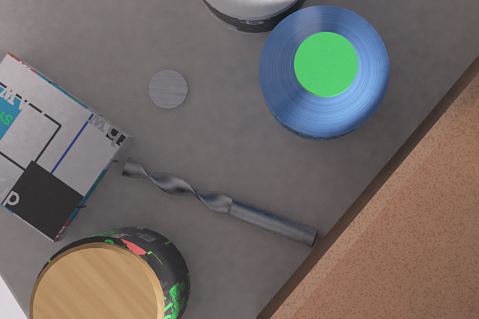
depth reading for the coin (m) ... 0.8
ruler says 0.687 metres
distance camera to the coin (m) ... 0.687
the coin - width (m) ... 0.019
